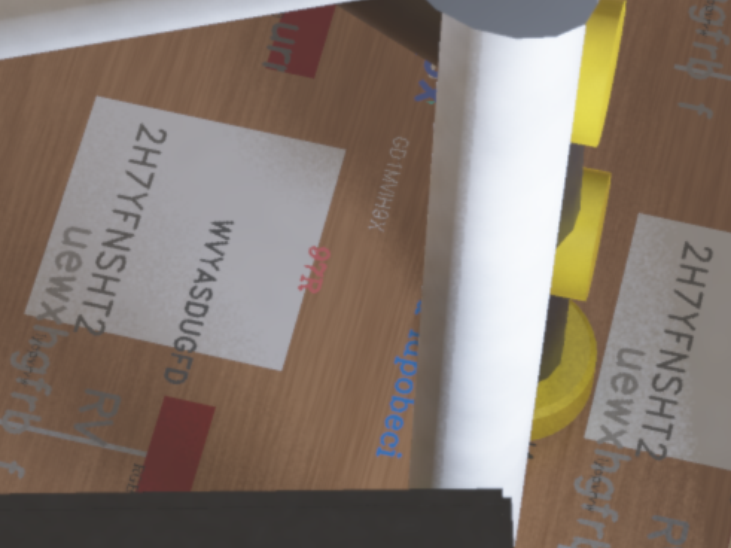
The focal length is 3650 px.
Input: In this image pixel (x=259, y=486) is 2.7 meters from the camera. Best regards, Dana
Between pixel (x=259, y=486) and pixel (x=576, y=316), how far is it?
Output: It comes to 0.27 meters.
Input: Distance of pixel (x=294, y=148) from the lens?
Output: That's 2.85 meters.
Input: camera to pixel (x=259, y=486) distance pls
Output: It's 2.7 meters.
